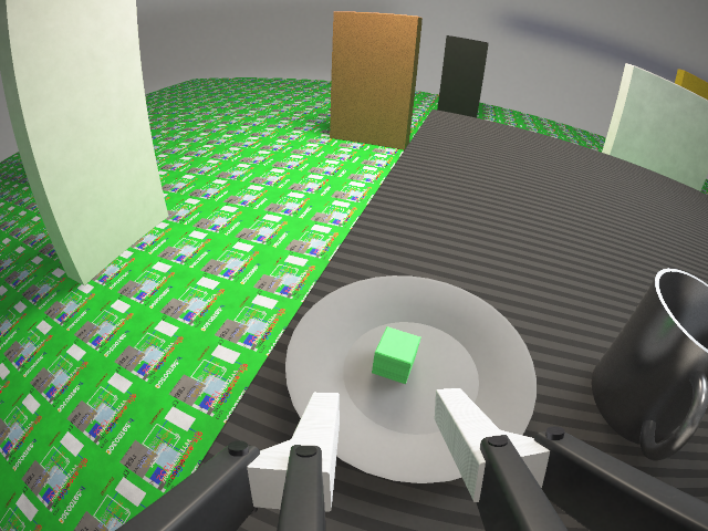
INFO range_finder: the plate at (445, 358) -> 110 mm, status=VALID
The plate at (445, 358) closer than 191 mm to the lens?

Yes.

